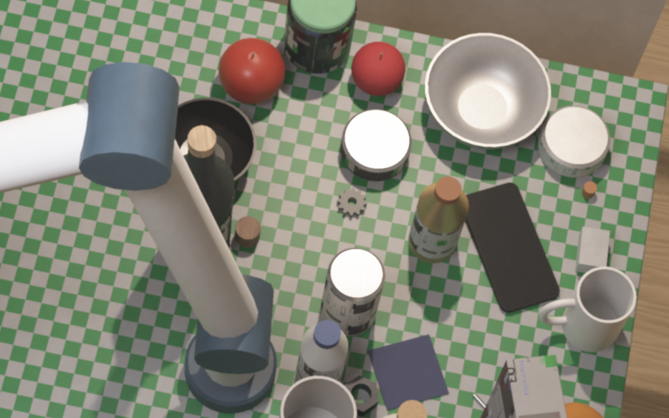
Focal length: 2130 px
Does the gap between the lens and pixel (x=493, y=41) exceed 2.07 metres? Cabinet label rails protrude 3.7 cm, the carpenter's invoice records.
Yes

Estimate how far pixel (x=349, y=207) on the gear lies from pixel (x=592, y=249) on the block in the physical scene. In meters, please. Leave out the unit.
0.29

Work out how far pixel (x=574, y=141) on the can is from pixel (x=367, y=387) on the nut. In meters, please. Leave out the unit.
0.4

